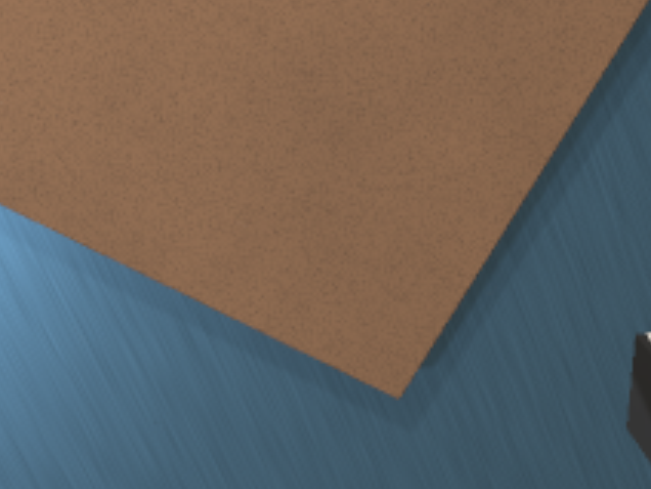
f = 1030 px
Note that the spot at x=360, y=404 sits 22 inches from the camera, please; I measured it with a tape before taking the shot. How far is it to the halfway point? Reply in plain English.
It works out to 11 inches.
